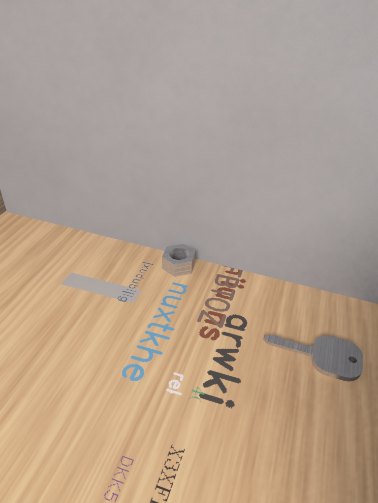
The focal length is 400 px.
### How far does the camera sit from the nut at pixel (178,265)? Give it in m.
0.247 m

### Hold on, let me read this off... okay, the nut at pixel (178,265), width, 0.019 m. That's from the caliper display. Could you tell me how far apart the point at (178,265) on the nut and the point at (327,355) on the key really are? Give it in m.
0.091 m

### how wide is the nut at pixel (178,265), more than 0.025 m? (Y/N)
N

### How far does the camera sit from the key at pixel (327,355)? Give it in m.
0.186 m

